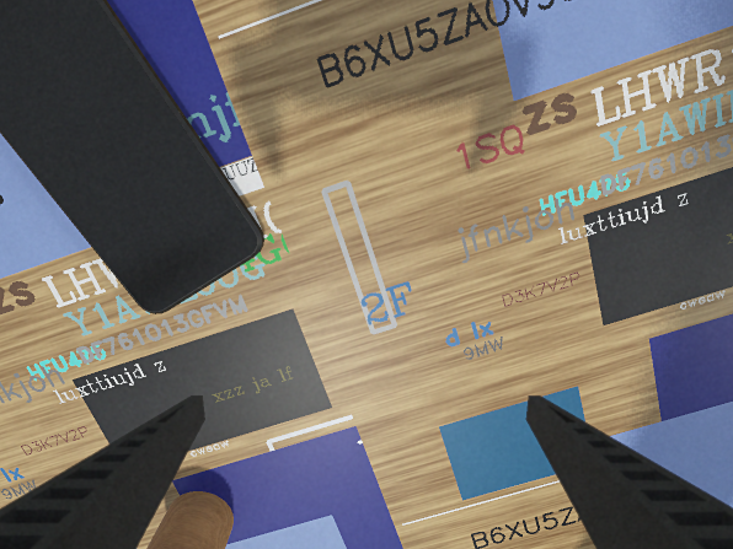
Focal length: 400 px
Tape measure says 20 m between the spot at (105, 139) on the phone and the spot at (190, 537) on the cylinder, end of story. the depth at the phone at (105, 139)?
~18 cm

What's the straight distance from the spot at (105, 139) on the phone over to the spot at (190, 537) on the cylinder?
About 20 cm, going by the photo. Is 20 m a typo?

